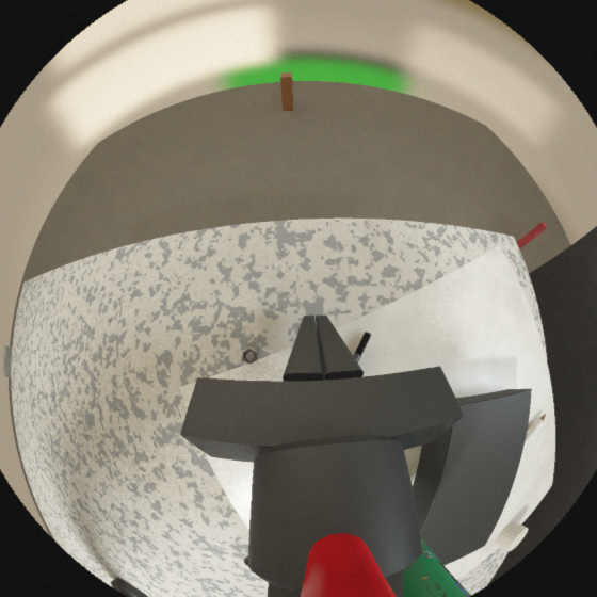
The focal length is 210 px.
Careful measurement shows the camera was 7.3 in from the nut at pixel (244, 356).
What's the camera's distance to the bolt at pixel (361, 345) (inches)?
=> 7.2
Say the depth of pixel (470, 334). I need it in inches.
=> 7.5
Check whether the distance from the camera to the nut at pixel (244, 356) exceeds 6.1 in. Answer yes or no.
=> yes
